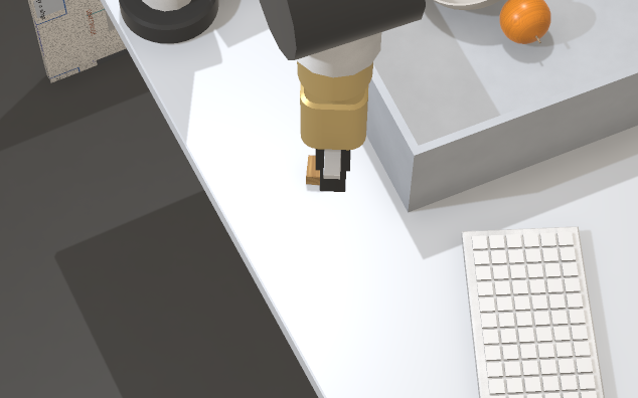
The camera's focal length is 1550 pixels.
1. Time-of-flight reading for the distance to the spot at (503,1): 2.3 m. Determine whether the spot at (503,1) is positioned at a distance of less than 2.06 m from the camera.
No.
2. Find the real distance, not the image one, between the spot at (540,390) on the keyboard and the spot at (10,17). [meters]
1.79 m.
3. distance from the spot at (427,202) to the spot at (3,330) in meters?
1.16 m.
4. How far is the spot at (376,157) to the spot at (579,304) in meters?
0.35 m.
